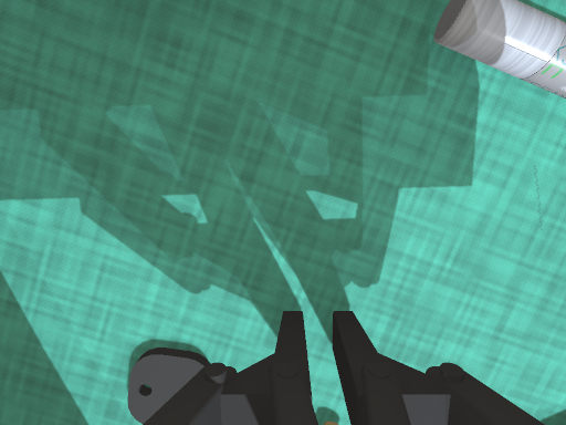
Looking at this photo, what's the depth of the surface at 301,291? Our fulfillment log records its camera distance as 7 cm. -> 7 cm
